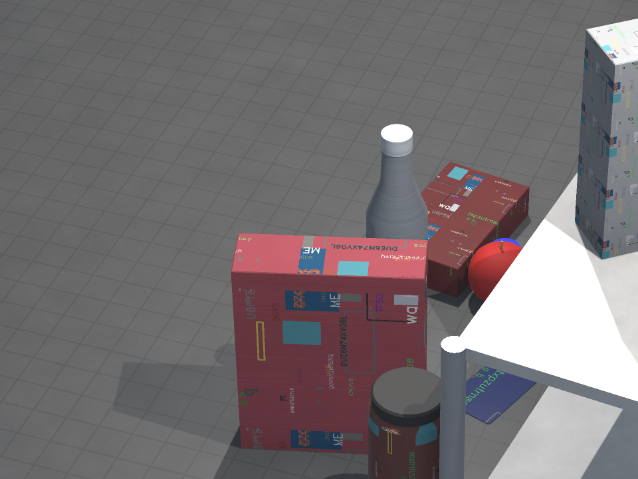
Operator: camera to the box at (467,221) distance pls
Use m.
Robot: It's 2.37 metres away.
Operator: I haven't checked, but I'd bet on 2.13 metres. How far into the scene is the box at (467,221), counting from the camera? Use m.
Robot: Looks like 2.37 metres.
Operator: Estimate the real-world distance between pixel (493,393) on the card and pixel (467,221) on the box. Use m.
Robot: approx 0.23 metres
